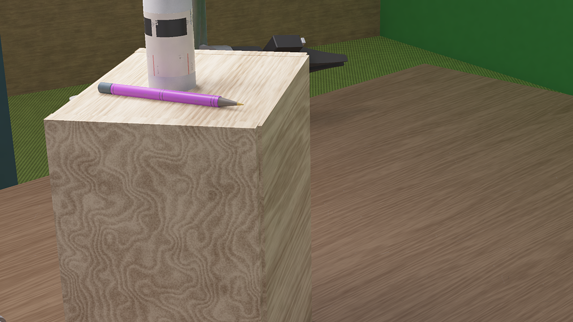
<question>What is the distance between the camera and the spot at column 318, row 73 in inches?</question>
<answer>202.4 inches</answer>
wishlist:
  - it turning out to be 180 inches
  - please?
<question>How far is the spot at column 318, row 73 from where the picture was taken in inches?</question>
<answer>202.4 inches</answer>
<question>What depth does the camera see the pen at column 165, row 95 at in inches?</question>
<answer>35.1 inches</answer>
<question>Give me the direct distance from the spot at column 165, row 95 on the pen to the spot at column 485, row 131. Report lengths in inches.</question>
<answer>39.9 inches</answer>
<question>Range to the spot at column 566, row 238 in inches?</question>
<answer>53.6 inches</answer>
